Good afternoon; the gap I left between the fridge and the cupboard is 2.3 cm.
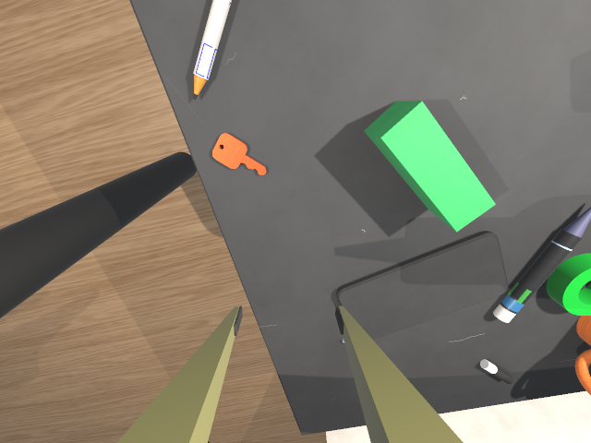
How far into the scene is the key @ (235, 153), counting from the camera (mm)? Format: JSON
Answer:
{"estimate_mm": 227}
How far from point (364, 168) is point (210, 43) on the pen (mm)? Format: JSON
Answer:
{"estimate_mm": 146}
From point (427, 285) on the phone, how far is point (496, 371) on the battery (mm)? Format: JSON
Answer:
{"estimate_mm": 154}
